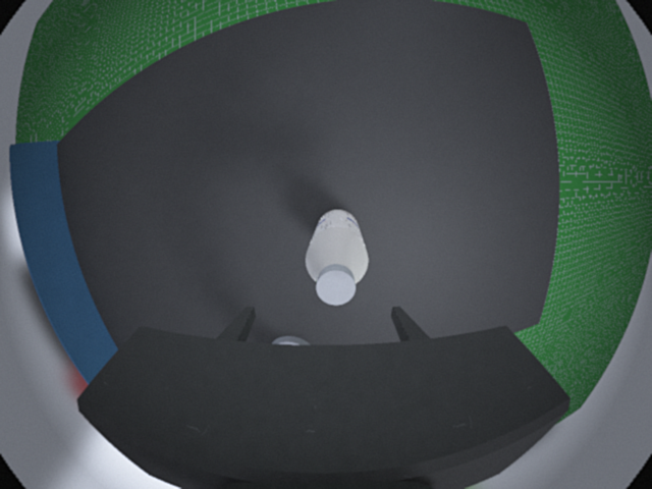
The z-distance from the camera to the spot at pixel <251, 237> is 36.9 cm.
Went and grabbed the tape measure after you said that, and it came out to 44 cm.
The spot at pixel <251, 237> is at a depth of 44 cm.
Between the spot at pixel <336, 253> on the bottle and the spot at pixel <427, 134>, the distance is 28.8 cm.
